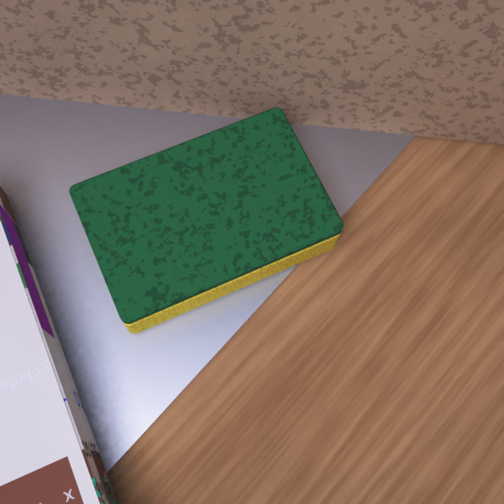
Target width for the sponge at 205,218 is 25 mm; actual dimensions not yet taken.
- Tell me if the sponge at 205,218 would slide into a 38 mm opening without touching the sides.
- nope
